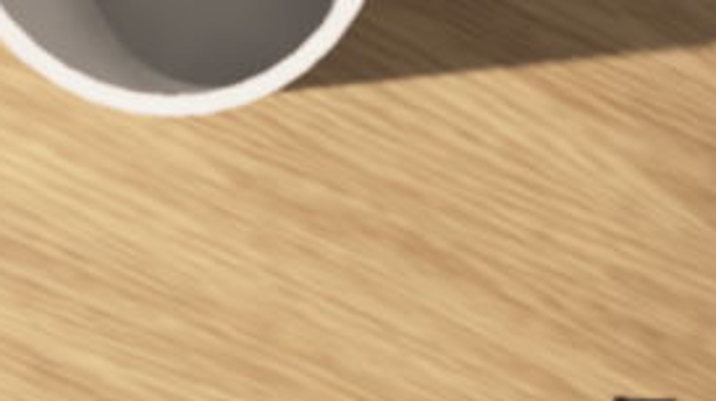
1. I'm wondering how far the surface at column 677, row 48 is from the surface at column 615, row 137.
Approximately 1.1 inches.
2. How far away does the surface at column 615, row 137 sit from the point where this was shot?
Approximately 9.8 inches.
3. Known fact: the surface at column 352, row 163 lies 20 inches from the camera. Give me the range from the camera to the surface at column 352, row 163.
20 inches.
